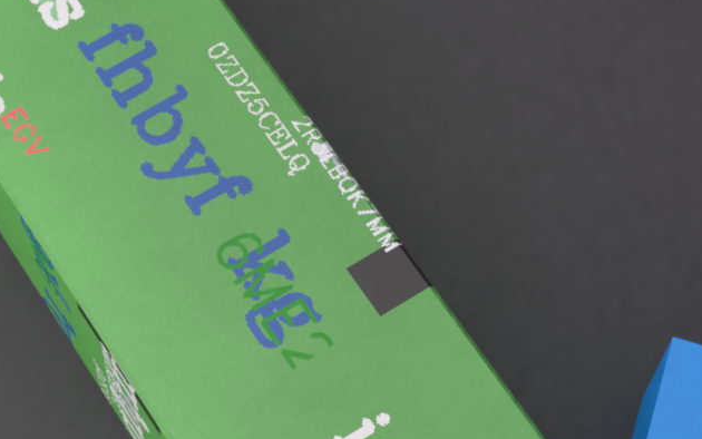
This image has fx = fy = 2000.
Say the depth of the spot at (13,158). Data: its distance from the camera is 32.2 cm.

32.2 cm

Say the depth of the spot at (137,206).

31.9 cm

